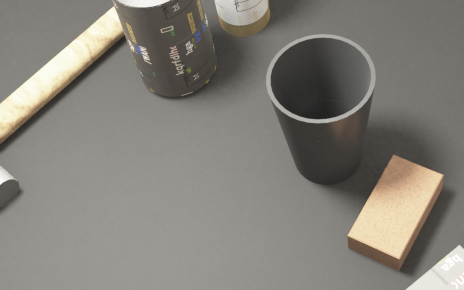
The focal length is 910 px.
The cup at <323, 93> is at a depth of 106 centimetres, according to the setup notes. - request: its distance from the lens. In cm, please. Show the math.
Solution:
Depth ≈ 106.0 cm, as given
So the depth is 106.0 cm.
